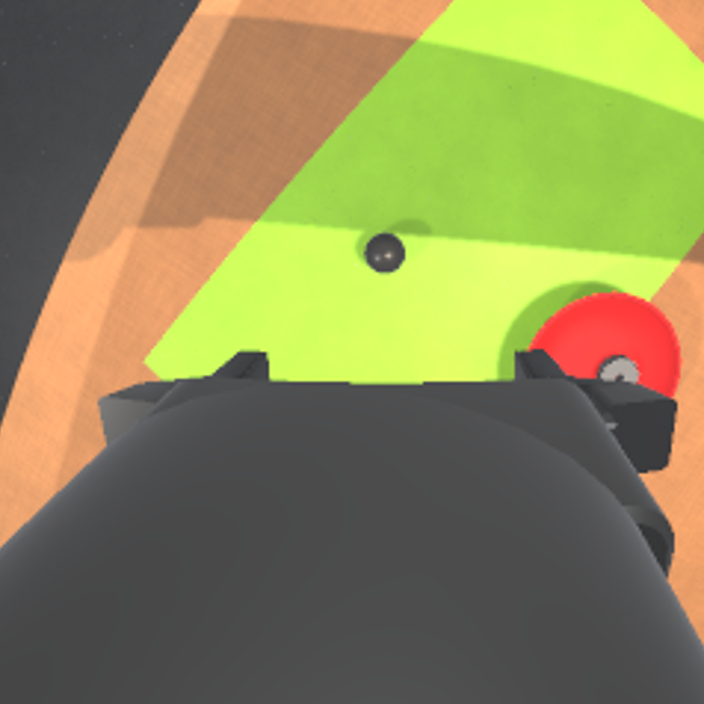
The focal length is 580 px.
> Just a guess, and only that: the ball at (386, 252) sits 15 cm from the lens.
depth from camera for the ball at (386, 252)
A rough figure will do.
38 cm
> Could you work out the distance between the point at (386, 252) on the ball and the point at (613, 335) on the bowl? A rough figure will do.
18 cm
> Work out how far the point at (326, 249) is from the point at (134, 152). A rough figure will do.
16 cm
